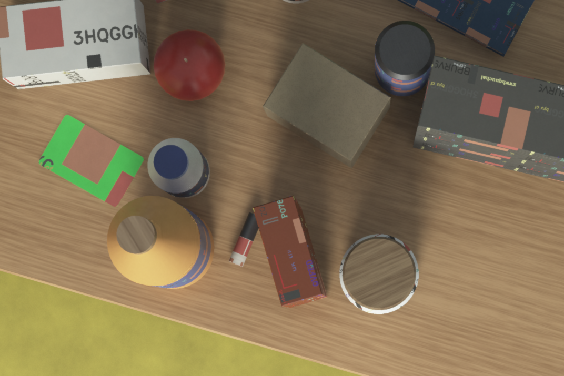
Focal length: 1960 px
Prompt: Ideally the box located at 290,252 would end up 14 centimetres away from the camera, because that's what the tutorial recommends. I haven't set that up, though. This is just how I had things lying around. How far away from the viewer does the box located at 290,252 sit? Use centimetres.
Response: Somewhere near 165 cm.

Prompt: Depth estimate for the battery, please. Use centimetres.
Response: It's 182 cm away.

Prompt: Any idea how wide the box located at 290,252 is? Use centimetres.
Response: Probably around 4 cm.

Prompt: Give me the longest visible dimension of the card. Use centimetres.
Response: Around 9 cm, longest side.

